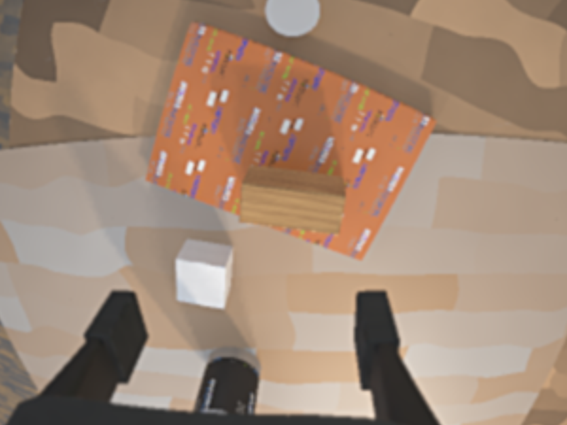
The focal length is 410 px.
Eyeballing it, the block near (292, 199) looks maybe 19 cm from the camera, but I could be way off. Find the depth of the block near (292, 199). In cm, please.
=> 26.8 cm
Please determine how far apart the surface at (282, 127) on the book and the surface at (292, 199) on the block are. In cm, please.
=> 5.5 cm
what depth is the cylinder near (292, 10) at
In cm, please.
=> 23.7 cm
